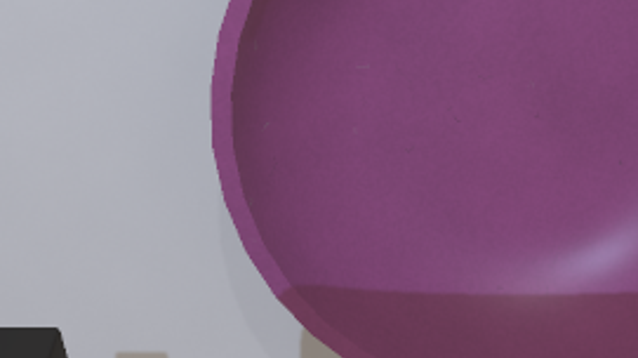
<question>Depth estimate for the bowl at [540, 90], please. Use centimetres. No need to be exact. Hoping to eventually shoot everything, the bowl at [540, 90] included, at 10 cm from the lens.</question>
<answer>14 cm</answer>
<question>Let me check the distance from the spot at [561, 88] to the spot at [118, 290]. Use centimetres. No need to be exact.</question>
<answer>9 cm</answer>
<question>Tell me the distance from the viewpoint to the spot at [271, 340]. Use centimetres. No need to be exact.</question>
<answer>17 cm</answer>
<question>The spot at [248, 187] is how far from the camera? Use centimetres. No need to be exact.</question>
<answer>13 cm</answer>
